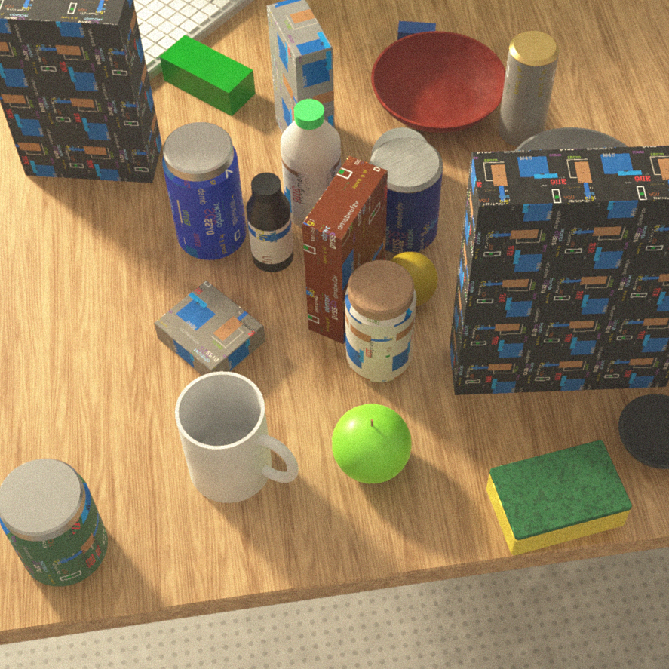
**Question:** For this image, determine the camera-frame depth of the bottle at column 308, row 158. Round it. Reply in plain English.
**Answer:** About 1.21 meters from the camera.

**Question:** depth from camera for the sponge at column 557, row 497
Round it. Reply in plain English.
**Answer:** That's 1.08 meters.

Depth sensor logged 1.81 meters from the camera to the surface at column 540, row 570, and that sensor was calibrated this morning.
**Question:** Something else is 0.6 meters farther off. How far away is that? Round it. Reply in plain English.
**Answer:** Going by the figure you gave, it's 2.41 meters.

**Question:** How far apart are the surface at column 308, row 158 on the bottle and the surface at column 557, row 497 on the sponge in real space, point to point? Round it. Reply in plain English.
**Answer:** It comes to 0.42 meters.

